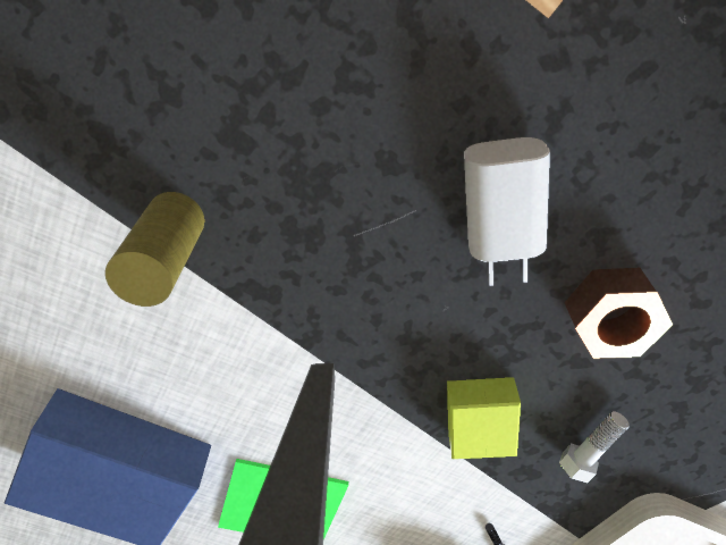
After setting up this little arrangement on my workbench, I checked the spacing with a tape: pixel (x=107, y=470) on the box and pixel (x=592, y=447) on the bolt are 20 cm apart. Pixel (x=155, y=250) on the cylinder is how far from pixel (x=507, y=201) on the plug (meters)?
0.103 m.

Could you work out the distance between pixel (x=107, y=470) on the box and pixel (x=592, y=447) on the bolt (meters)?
0.2 m.

